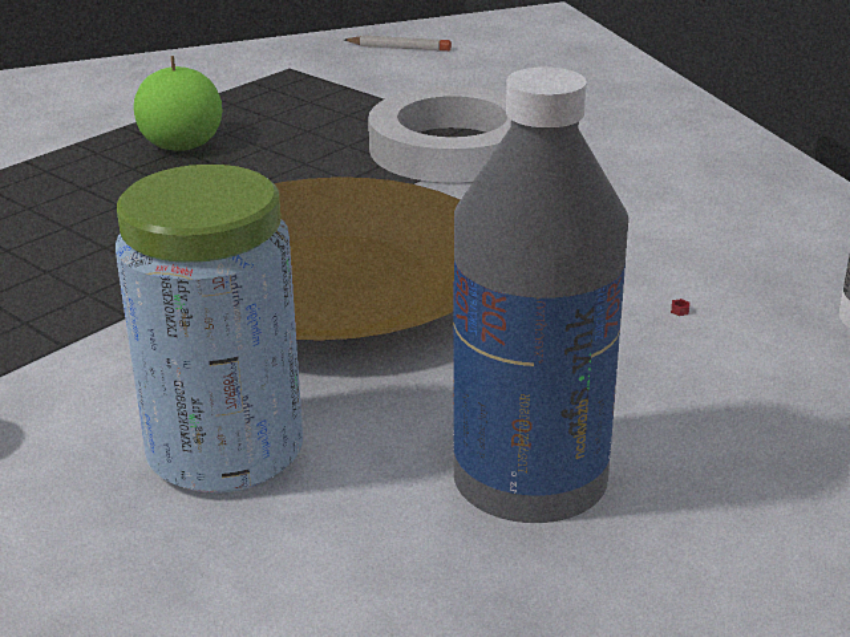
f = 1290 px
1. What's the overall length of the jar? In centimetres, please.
14.2 cm.
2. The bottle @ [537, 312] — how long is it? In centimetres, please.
19.1 cm.
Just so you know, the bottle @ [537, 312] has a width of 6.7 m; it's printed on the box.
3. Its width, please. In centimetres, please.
That 6.7 m doesn't fit this picture. I'd estimate 6.7 cm.
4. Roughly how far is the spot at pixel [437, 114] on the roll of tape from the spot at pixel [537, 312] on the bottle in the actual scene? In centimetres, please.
45.3 cm.
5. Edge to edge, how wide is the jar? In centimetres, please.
7 cm.
